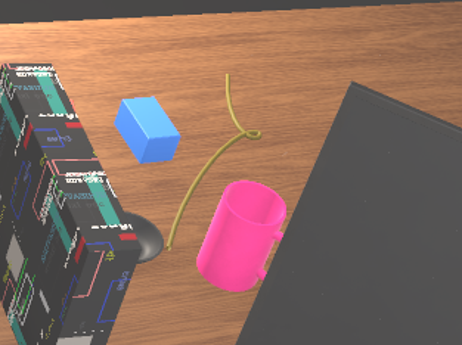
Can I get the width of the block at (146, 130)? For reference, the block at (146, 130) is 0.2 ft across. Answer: 0.2 ft, going by the figure you gave.
